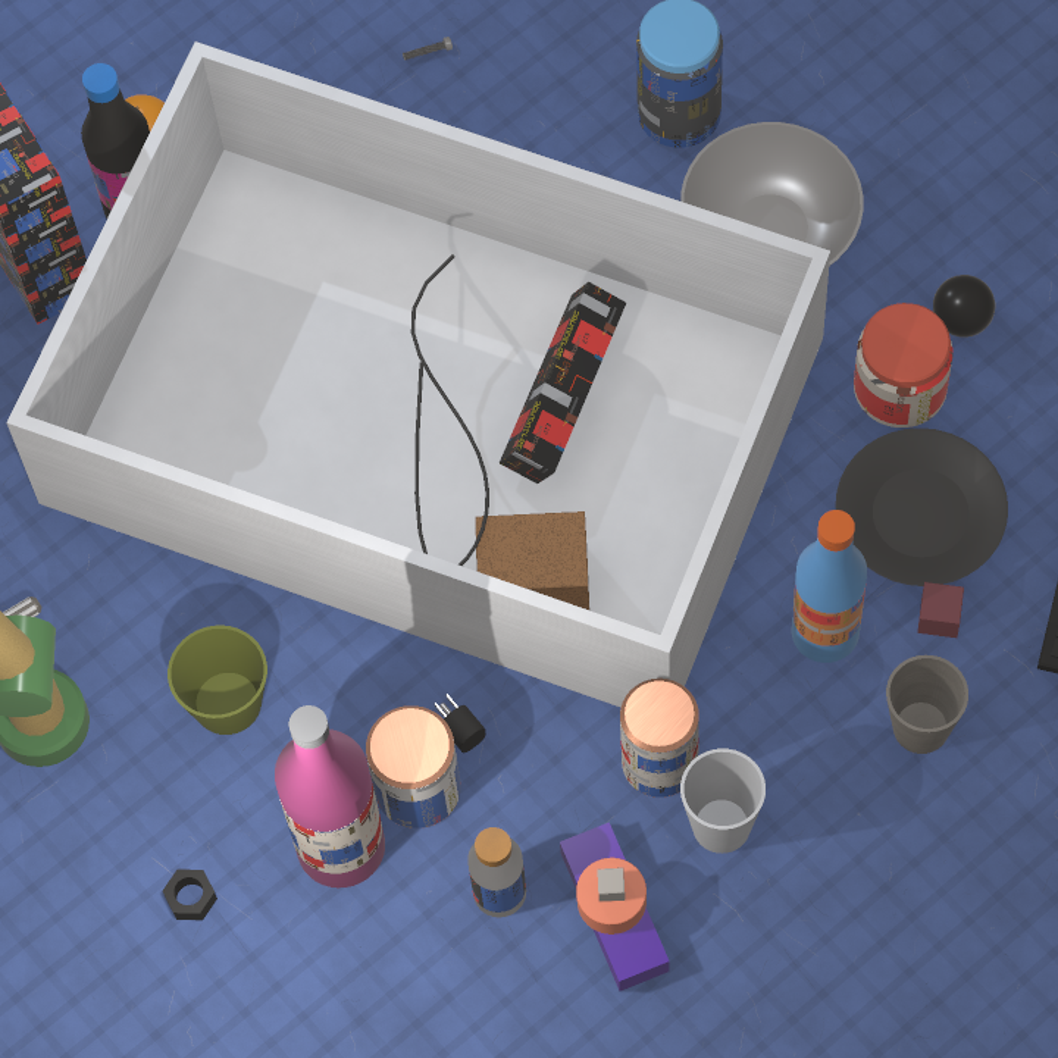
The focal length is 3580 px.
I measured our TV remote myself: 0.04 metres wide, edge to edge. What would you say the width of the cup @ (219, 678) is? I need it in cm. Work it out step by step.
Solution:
Distance from the camera ≈ 306.1 cm
Endpoints: (185, 639), (258, 712)
Size in pixels = √((258 - 185)² + (712 - 639)²) = 103 px
Real size = distance from the camera · size in pixels / focal length = 306.1 · 103 / 3580 = 8.8 cm
